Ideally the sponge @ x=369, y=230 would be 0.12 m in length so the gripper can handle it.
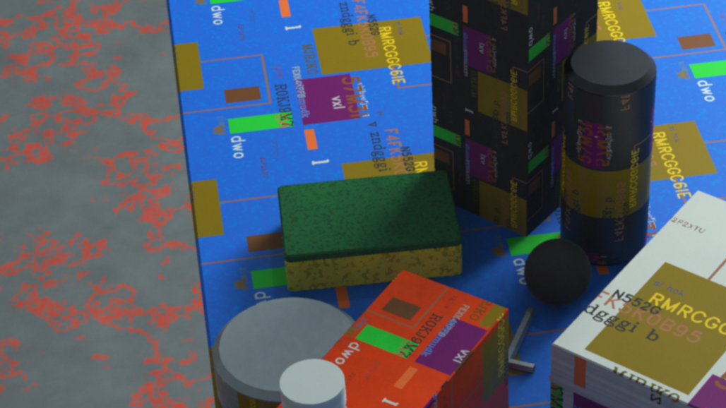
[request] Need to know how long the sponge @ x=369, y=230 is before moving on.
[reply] Estimated 0.105 m.
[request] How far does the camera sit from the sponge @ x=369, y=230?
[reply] Roughly 1.191 m.
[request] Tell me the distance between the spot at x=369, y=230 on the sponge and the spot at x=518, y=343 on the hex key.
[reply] Roughly 0.117 m.
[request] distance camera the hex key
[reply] 1.151 m from the camera.
